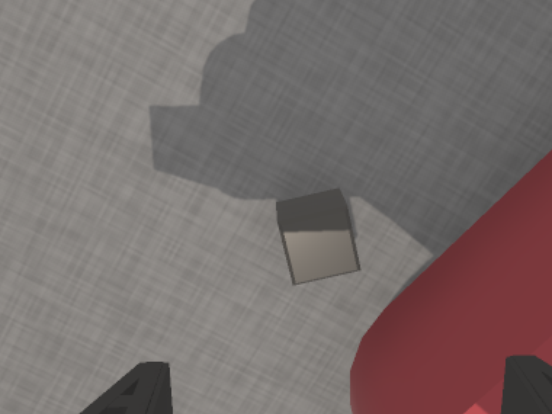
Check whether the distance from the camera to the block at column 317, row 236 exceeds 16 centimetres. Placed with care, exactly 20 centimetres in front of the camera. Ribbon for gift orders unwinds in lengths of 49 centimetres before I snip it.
yep

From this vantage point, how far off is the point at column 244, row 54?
20 centimetres

